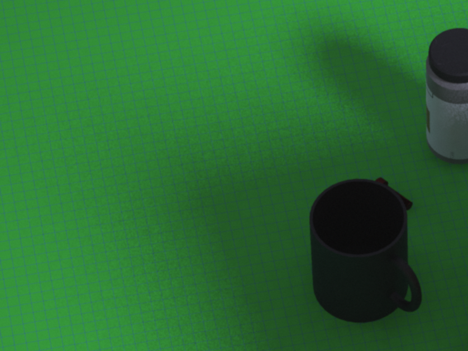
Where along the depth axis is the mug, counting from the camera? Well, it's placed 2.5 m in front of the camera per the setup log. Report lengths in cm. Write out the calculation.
Distance from the camera ≈ 250.0 cm (given)
So the depth is 250.0 cm.
